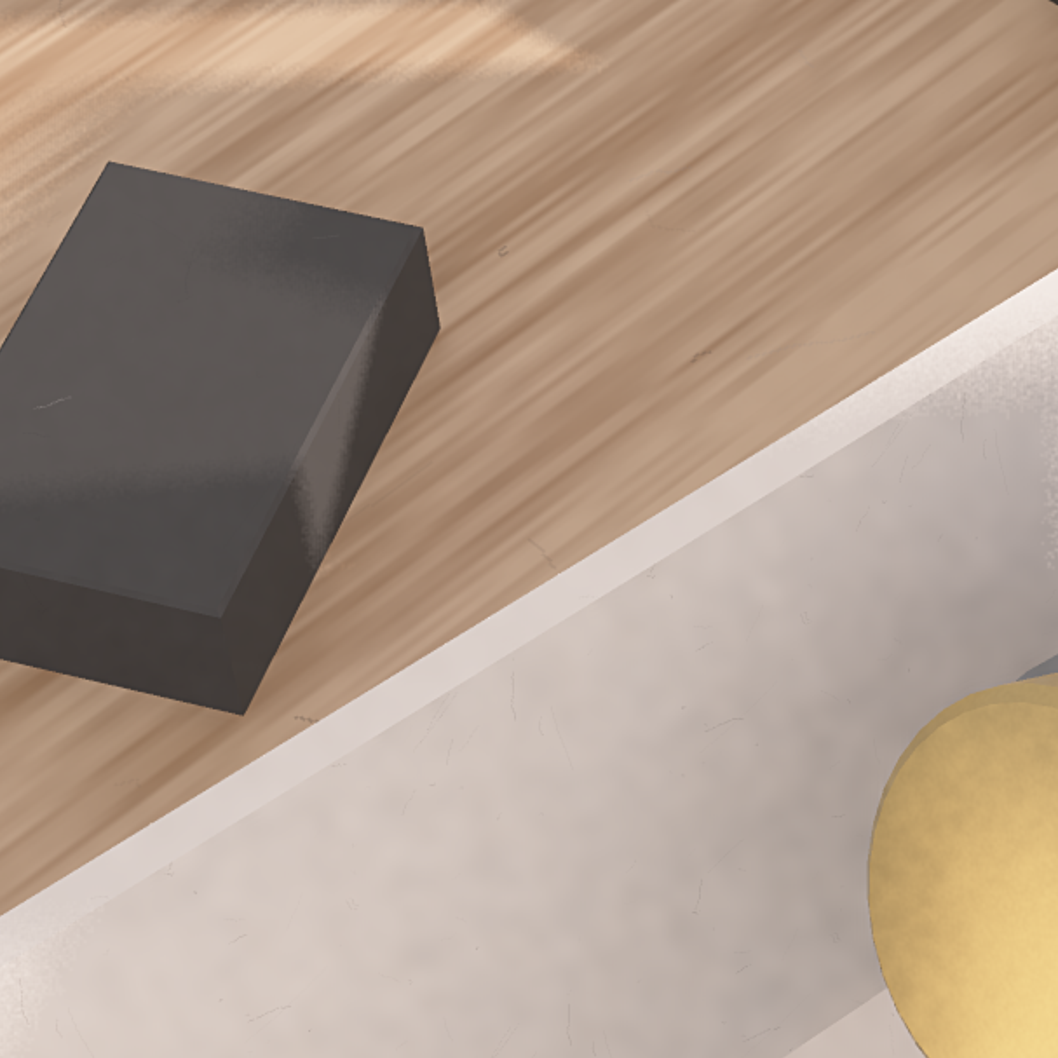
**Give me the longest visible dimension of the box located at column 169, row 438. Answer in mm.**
85 millimetres

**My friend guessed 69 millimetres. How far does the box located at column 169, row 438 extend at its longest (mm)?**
85 millimetres

